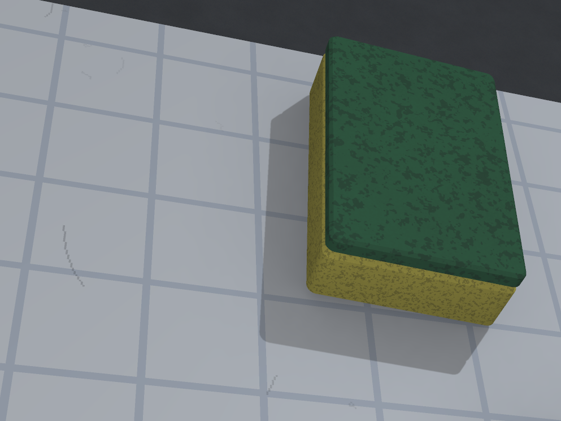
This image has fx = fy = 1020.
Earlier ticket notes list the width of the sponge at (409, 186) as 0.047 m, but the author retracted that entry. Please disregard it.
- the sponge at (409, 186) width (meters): 0.063
